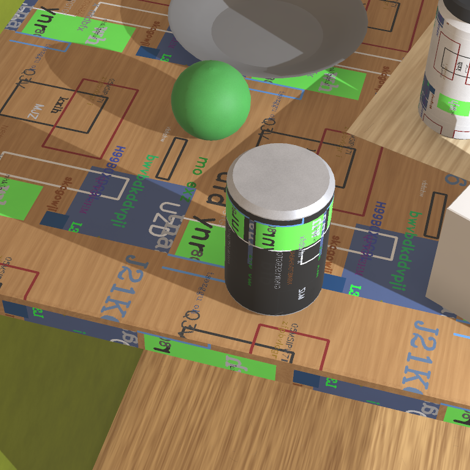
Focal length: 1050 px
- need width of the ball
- 65 mm
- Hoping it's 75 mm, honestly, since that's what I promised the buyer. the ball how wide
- 65 mm
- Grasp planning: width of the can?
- 72 mm
